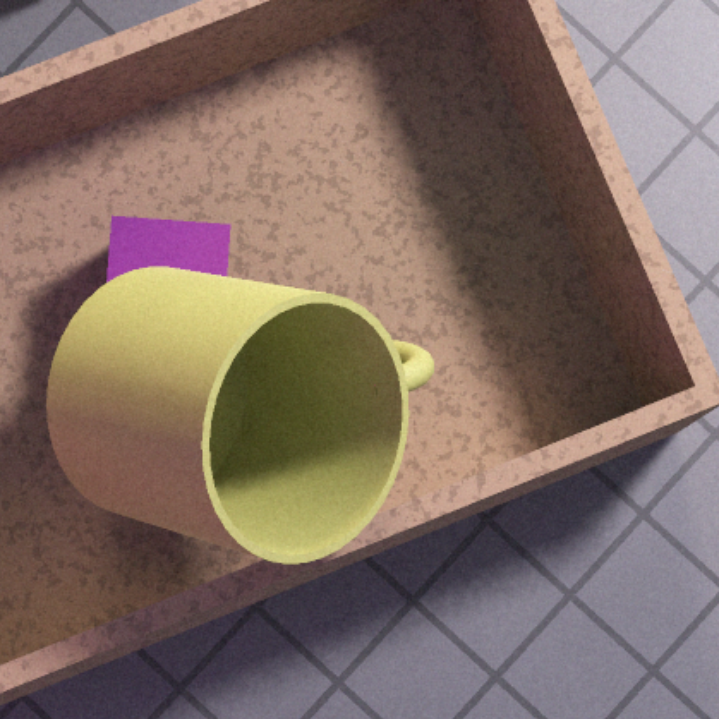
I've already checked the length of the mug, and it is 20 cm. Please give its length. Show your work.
Physical size ≈ 20.0 cm, as given
So the length is 20.0 cm.
